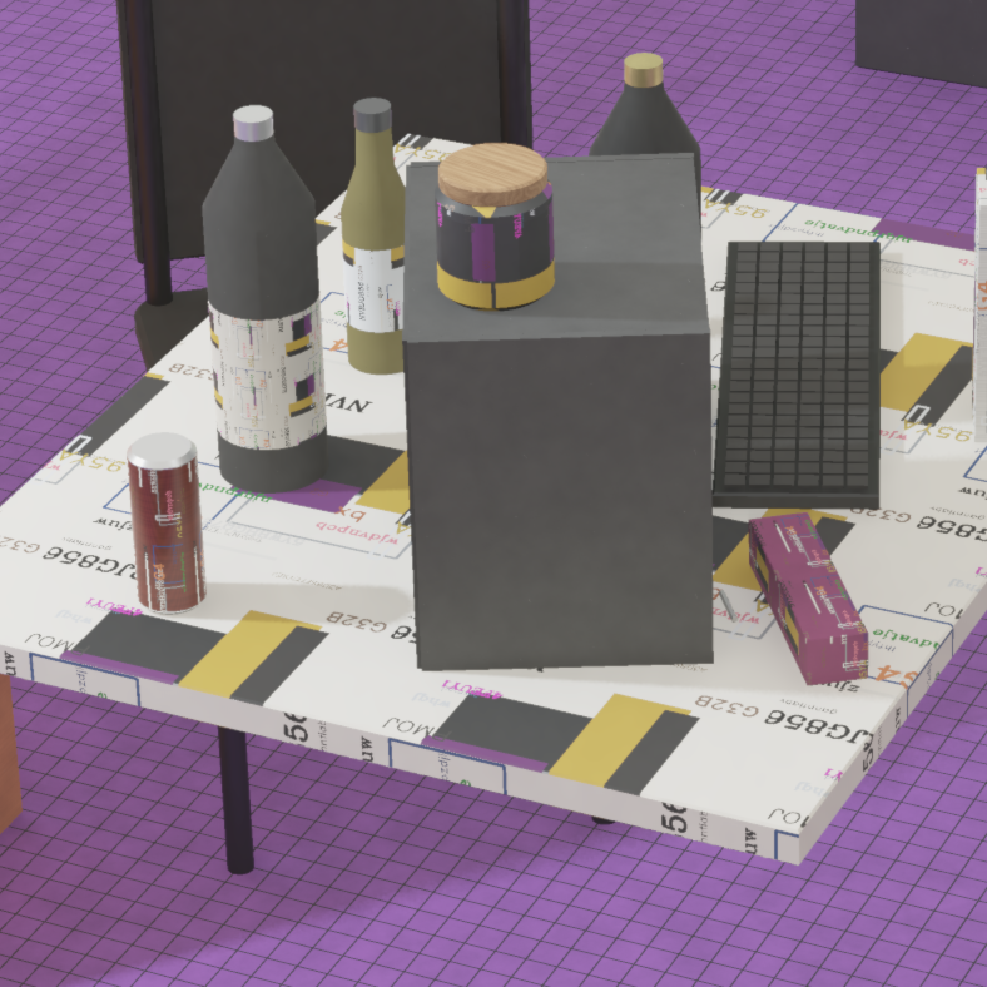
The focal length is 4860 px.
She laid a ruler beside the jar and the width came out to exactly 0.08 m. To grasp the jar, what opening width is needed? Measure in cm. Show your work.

True size: about 8.0 cm (from the question)
So the width is 8.0 cm.
